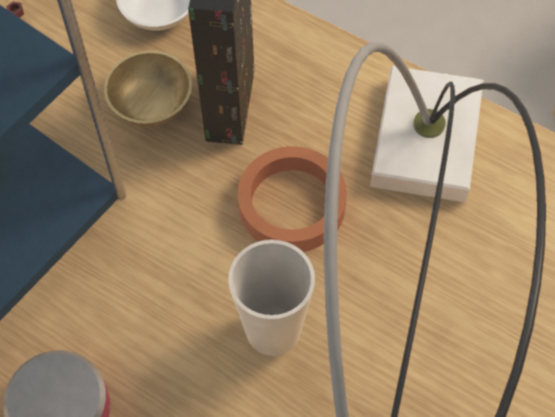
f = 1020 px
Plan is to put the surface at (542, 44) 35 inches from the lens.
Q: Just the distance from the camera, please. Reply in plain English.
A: The surface at (542, 44) has a depth from the camera of 86.7 inches.
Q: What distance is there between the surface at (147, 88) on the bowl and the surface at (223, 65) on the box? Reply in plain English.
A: In the real scene, the surface at (147, 88) on the bowl and the surface at (223, 65) on the box are separated by 6.4 inches, point to point.
